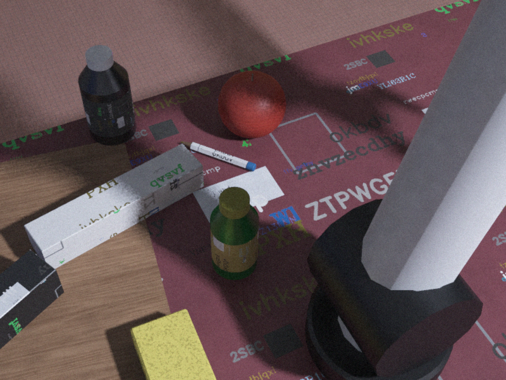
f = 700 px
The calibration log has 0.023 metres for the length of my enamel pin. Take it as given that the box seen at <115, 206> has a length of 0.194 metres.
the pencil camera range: 0.812 metres
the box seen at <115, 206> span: 0.194 metres
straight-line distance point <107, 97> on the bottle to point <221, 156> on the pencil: 0.144 metres
